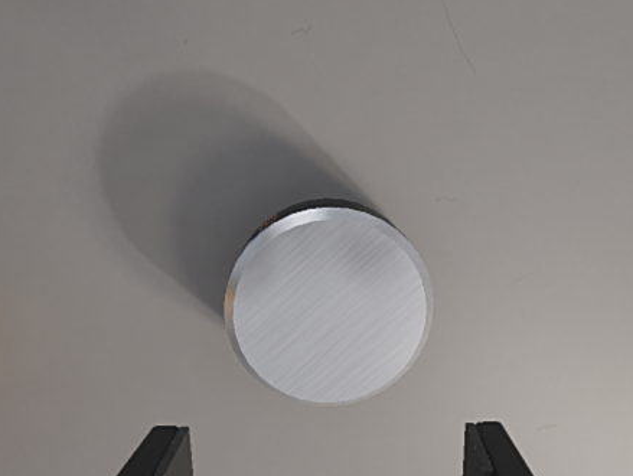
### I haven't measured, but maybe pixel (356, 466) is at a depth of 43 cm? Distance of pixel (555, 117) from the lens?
22.6 cm or so.

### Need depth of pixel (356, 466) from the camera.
I'd estimate 26 cm.

